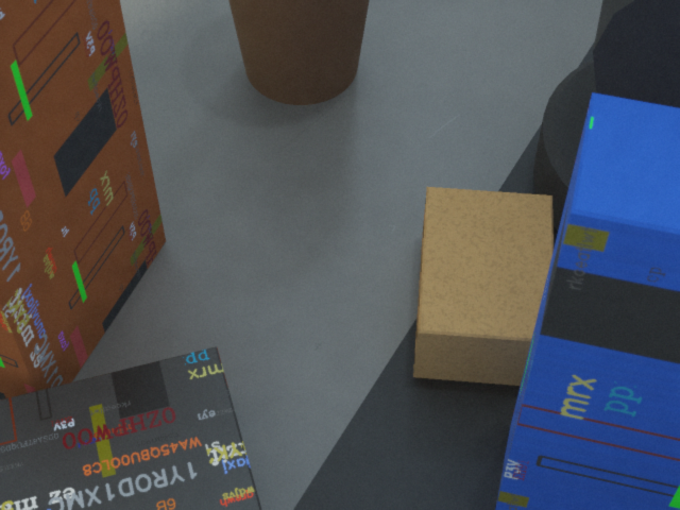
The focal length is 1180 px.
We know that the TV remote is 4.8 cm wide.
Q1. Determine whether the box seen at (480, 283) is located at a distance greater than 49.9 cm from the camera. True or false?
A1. false

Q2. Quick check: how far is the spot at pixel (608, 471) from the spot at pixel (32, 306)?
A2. 19.2 cm

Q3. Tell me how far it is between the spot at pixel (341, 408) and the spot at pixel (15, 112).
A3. 16.4 cm

